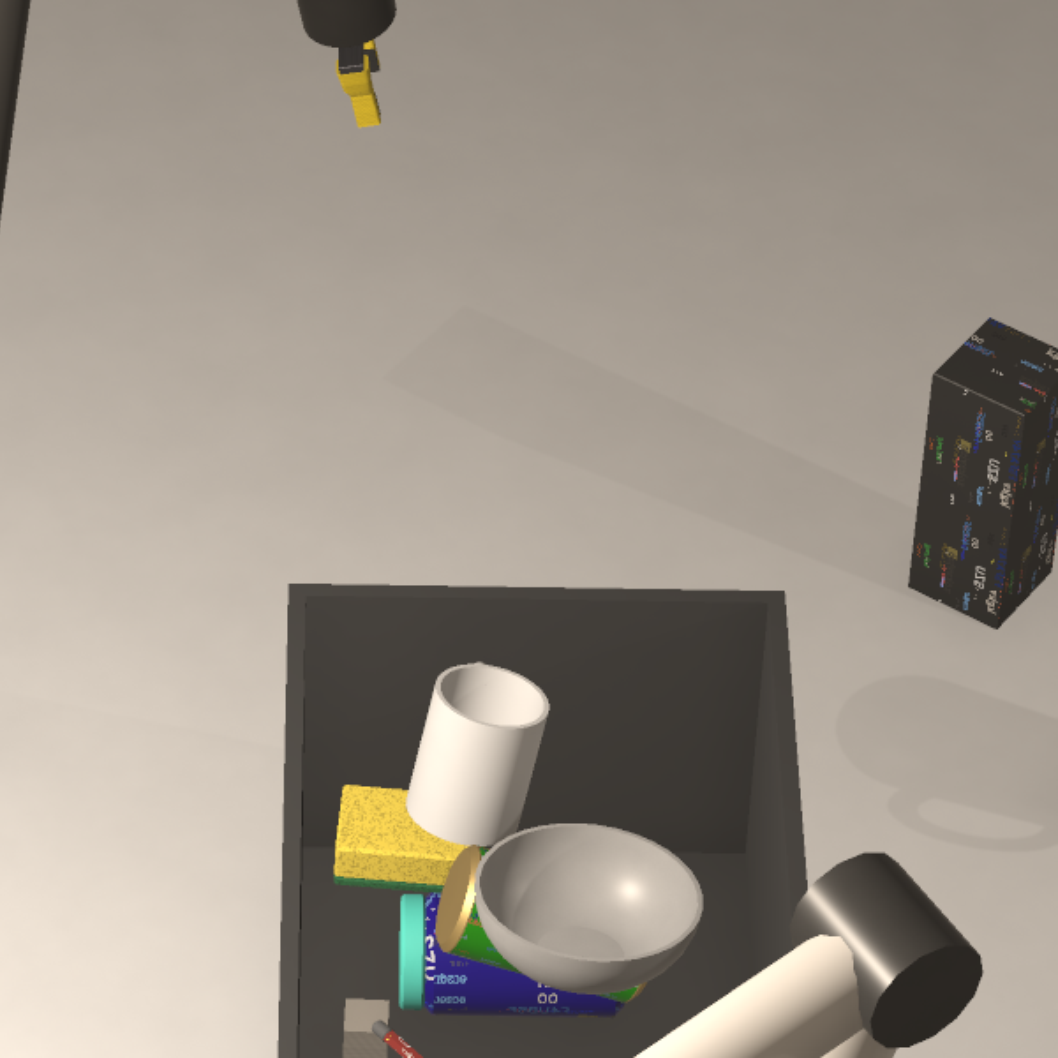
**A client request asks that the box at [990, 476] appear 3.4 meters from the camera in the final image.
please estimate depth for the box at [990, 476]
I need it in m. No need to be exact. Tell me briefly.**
Its depth is about 3.5 meters.

